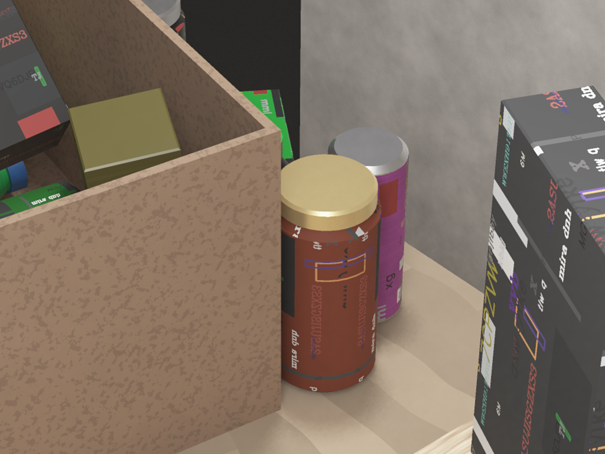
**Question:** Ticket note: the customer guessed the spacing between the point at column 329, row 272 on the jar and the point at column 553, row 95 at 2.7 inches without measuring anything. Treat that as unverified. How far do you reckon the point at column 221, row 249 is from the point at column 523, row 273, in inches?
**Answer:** 18.5 inches.

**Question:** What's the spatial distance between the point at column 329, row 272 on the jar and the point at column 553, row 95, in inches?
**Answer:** 20.5 inches.

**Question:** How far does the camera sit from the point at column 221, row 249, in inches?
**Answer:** 43.3 inches.

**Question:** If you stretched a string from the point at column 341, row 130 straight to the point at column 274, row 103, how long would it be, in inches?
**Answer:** 21.9 inches.

